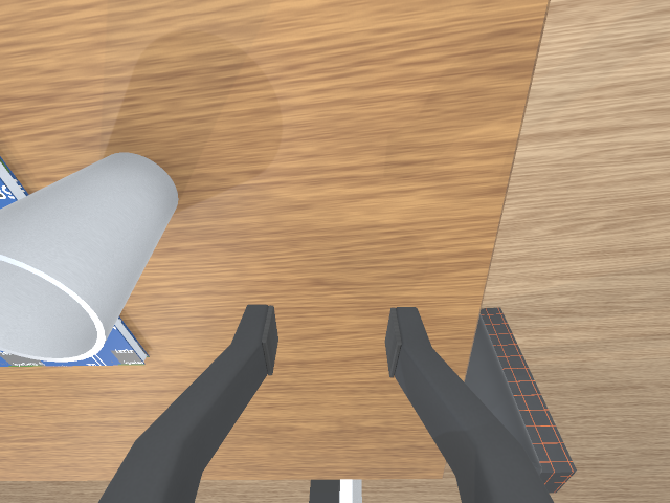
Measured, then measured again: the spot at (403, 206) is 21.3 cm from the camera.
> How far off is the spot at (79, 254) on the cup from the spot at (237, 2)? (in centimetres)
12.8 cm.
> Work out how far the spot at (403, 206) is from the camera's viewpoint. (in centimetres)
21.3 cm.
